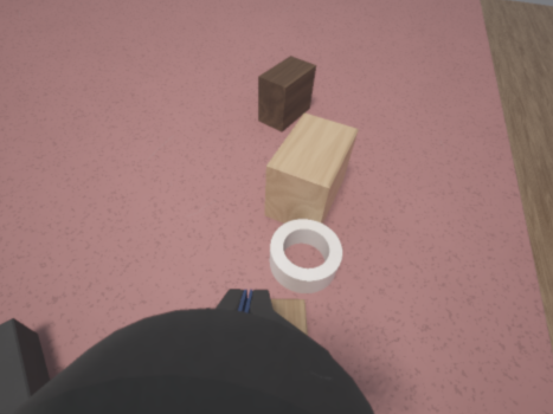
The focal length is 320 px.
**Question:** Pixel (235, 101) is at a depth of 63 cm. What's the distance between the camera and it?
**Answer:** 63 cm

